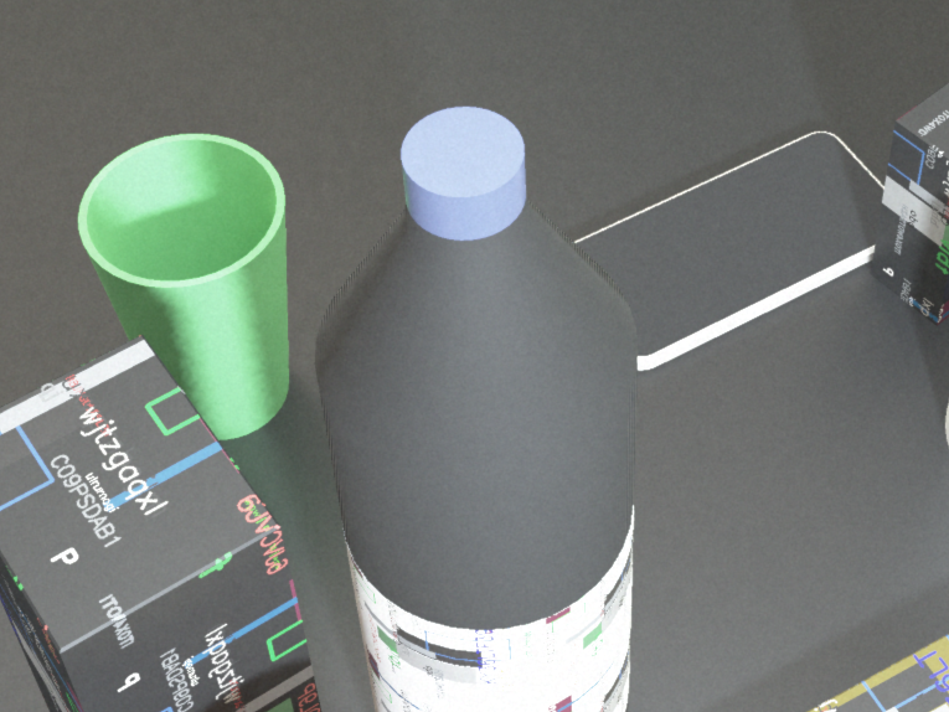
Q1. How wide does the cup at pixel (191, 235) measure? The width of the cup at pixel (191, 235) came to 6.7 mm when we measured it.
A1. Roughly 6.7 centimeters. The 6.7 mm figure must have the wrong number or unit.

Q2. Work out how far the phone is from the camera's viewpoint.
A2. 86.7 centimeters

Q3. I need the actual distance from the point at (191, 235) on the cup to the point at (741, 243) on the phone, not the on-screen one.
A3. 23.3 centimeters

